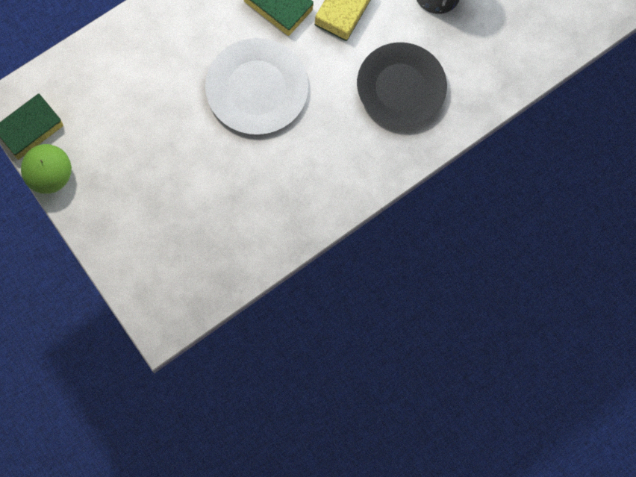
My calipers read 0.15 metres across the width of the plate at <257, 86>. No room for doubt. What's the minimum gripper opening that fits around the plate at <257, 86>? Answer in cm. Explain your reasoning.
Real size ≈ 15.0 cm (given)
There's nothing to calculate: the width is 15.0 cm.
